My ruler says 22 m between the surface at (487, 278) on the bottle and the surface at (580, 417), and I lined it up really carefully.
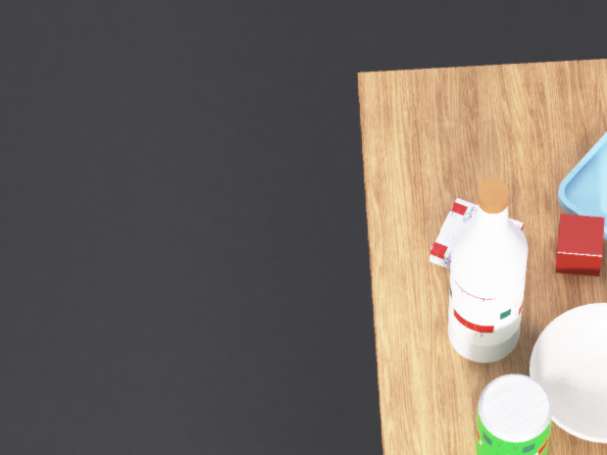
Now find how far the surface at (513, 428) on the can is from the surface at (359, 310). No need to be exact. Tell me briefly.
Close to 124cm.
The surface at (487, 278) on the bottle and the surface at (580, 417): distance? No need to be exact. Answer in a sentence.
Roughly 22cm. The 22 m figure must have the wrong number or unit.
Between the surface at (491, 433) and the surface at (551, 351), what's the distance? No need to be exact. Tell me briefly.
approx 17cm
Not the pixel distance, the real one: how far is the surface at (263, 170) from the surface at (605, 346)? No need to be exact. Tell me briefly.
Roughly 127cm in a straight line.
